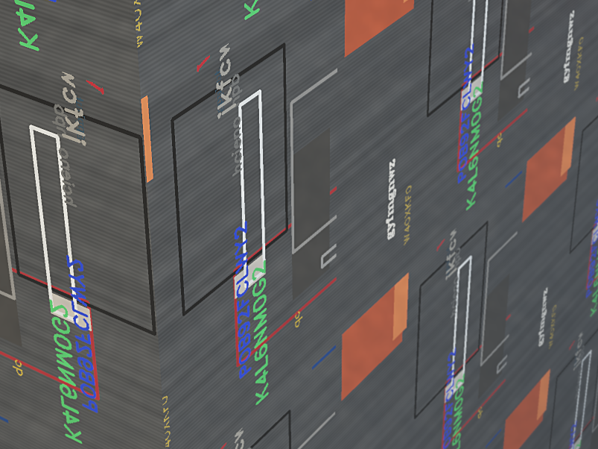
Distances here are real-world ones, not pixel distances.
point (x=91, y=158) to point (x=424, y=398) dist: 107 mm.
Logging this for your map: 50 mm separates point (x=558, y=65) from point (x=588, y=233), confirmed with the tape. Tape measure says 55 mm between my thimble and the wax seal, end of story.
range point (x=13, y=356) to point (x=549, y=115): 106 mm.
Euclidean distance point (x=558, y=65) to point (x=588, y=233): 50 mm.
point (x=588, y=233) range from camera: 301 mm.
